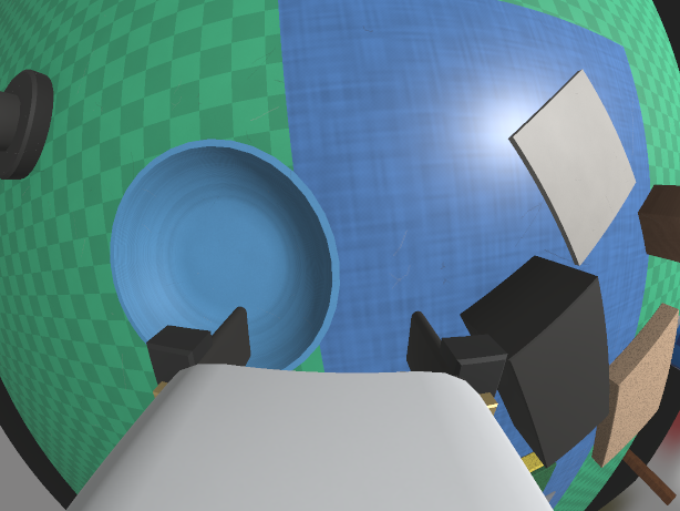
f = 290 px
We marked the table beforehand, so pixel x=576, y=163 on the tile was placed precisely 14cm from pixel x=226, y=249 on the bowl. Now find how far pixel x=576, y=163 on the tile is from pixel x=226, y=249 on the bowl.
14cm.

